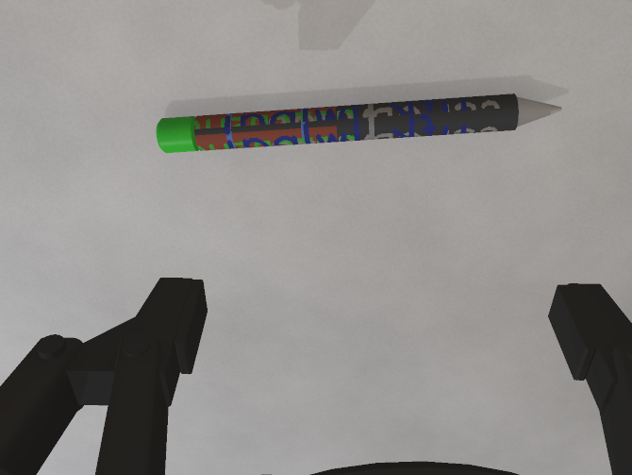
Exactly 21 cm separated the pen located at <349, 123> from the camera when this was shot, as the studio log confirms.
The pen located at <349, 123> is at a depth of 21 cm.
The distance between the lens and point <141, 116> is 22.5 cm.
